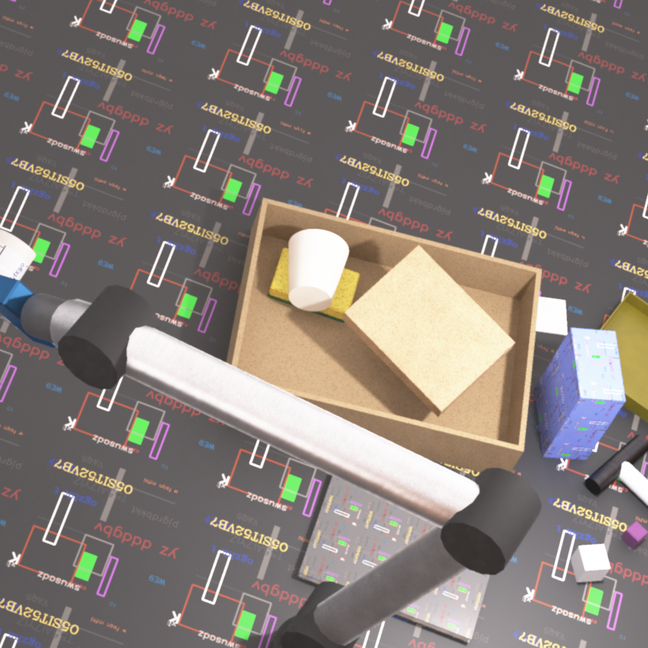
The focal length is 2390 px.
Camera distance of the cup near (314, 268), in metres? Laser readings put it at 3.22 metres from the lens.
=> 3.22 metres
